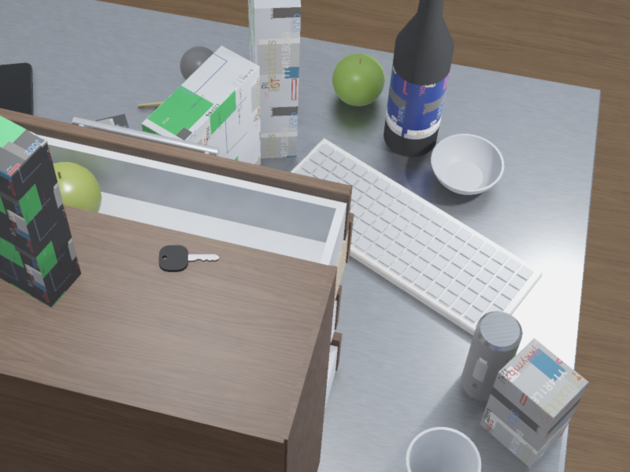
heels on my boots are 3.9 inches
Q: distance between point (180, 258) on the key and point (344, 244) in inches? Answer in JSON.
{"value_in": 8.1}
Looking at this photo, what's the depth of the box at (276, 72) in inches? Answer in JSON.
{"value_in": 57}
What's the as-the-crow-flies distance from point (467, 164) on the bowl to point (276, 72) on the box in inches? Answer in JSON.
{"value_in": 12.5}
